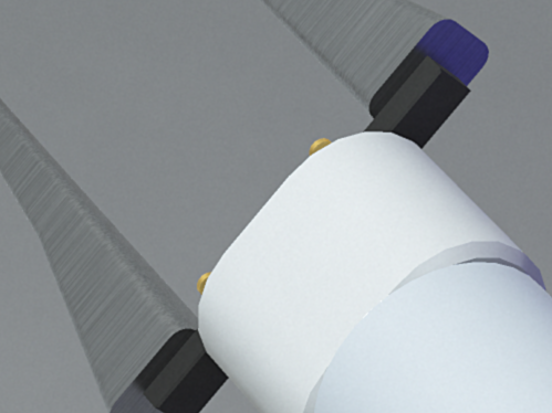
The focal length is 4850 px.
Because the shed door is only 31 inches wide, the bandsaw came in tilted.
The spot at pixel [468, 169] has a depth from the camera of 55 inches.
